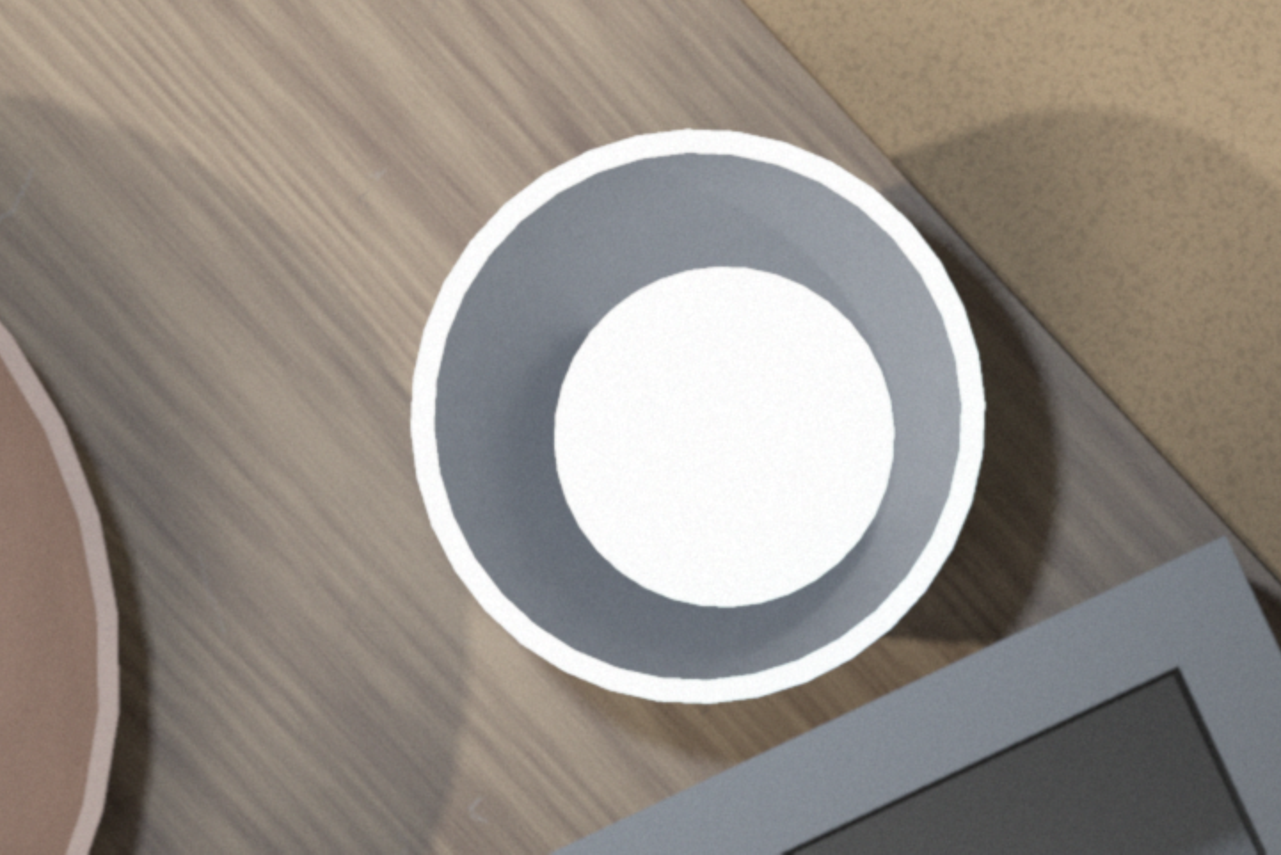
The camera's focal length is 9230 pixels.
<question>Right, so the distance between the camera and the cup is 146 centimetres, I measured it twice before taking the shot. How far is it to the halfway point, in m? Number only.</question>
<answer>0.73</answer>
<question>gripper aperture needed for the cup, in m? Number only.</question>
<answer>0.08</answer>
